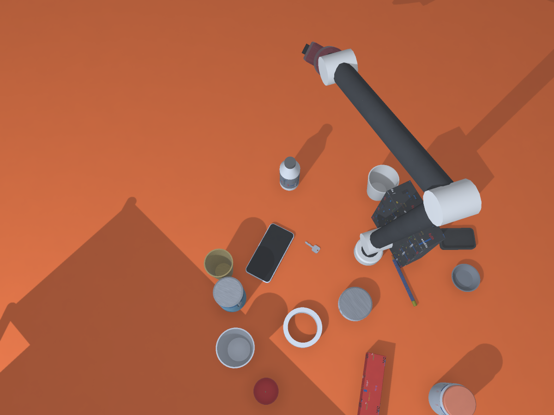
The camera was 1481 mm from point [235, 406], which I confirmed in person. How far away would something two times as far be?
That would be 2962 mm.
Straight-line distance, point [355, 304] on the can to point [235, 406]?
I get 518 mm.
